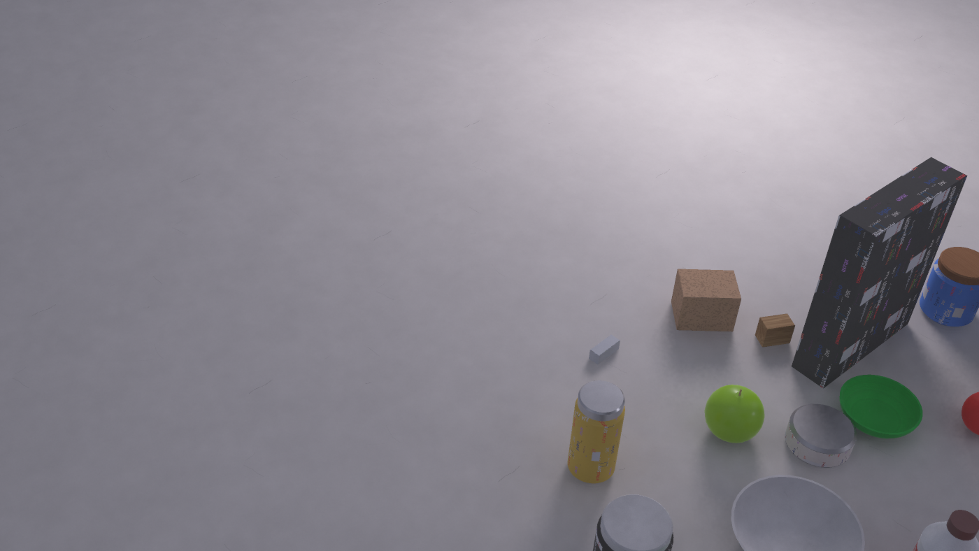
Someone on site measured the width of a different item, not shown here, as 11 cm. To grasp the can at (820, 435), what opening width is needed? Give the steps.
Depth ≈ 135.7 cm
Edge pixels: (788, 423), (852, 447)
Size in pixels = √((852 − 788)² + (447 − 423)²) = 68 px
Focal length ≈ 1070 px
Real size = depth × size in pixels ÷ focal length = 135.7 × 68 ÷ 1070 = 8.6 cm
